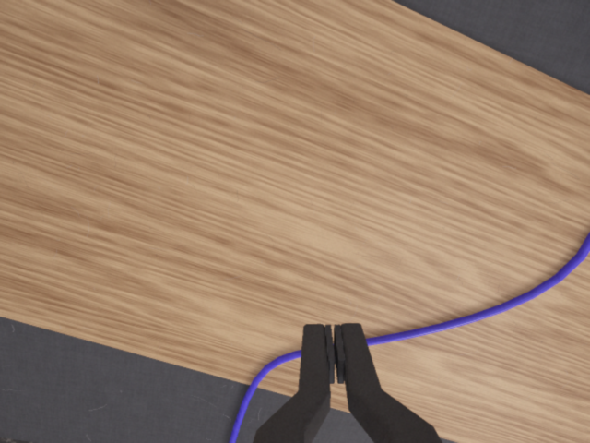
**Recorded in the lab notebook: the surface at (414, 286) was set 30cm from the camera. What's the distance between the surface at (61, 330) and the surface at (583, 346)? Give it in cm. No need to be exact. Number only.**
43

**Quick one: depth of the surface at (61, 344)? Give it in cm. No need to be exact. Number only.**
34

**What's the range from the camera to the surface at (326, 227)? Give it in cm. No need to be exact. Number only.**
28

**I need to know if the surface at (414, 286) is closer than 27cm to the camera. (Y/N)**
N

